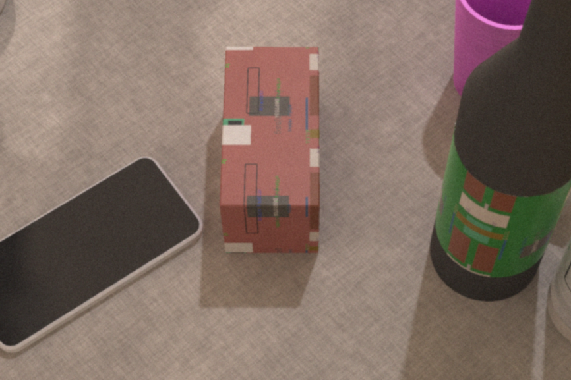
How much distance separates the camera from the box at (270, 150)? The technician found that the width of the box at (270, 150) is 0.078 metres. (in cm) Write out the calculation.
Physical size: about 7.8 cm (as stated)
Endpoints: (221, 149), (318, 149)
Size in the image = 318 - 221 = 97 px
Focal length: about 1190 px
Distance = focal length * physical size / size in the image = 1190 * 7.8 / 97 = 95.7 cm
